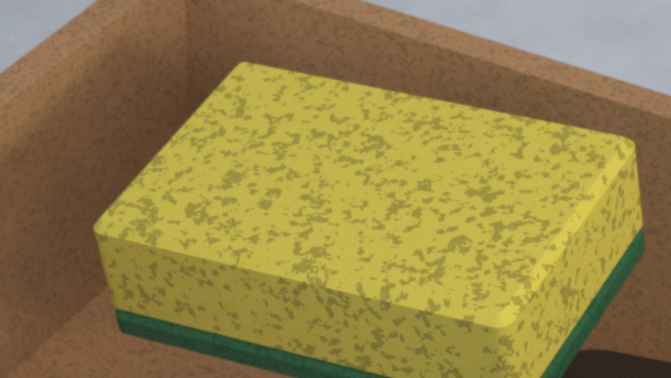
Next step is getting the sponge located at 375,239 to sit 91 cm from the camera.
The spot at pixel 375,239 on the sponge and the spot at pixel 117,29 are 11.8 cm apart.
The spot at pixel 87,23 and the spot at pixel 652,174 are 13.5 cm apart.
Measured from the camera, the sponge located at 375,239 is 54.2 cm away.
